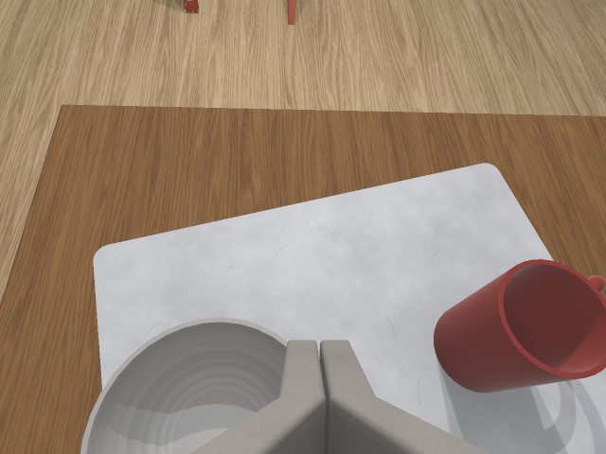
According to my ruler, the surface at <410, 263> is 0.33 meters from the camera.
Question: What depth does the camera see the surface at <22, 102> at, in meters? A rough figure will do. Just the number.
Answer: 1.5

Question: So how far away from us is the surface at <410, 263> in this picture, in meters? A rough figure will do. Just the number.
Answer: 0.33

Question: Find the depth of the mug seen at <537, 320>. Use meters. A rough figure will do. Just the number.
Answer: 0.27

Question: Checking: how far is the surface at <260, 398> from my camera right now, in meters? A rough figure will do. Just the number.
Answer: 0.27

